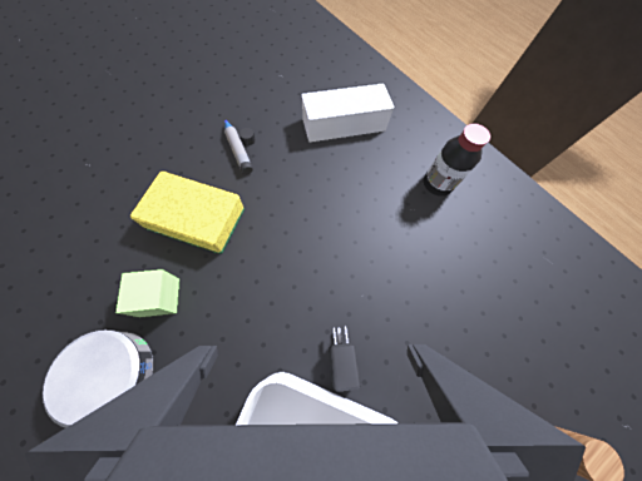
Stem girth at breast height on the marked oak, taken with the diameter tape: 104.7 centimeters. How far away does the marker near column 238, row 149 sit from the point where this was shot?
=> 38.6 centimeters
